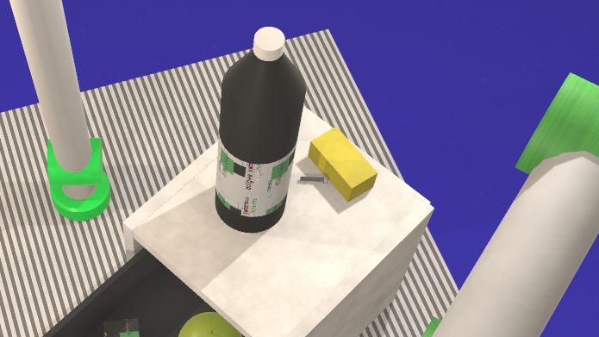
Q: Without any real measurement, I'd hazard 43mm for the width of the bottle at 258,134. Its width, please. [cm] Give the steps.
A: Depth ~ 105.9 cm
Edge pixels: (219, 126), (298, 132)
Apparent span = sqrt((298 - 219)**2 + (132 - 126)**2) = 79 px
Focal length ~ 990 px
Real span = depth * apparent span / focal length = 105.9 * 79 / 990 = 8.5 cm
